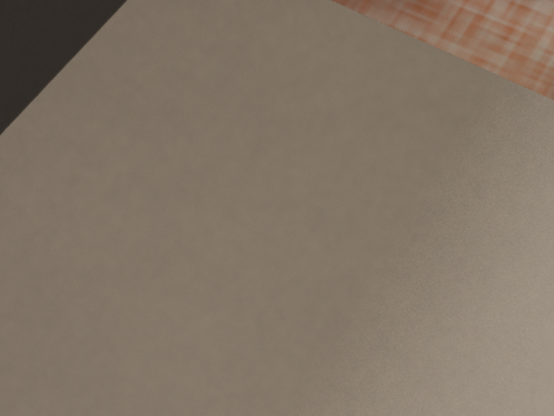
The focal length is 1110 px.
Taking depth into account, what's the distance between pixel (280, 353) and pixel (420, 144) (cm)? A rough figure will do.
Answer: From pixel (280, 353) to pixel (420, 144) it is 10 cm.
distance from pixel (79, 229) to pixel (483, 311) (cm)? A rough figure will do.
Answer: The distance from pixel (79, 229) to pixel (483, 311) is 14 cm.
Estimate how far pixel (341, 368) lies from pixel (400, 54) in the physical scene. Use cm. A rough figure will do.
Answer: Straight-line distance, pixel (400, 54) to pixel (341, 368): 13 cm.
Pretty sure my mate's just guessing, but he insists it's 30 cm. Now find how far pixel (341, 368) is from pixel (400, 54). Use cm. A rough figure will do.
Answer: The direct distance between pixel (400, 54) and pixel (341, 368) works out to 13 cm.
